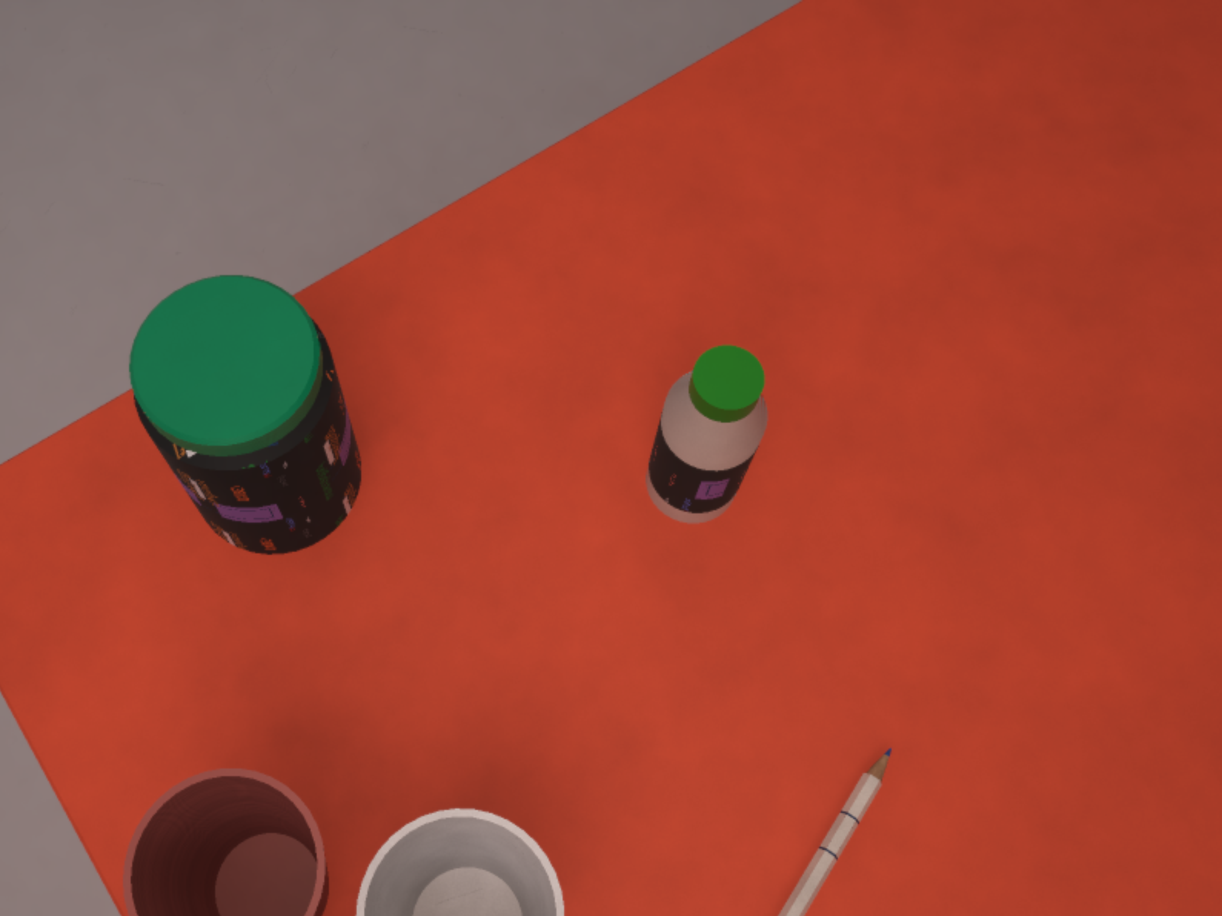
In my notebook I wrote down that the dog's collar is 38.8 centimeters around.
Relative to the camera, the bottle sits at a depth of 55.4 centimeters.
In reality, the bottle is 4.3 centimeters wide.
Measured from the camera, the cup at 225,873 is 58 centimeters away.
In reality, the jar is 8.1 centimeters wide.
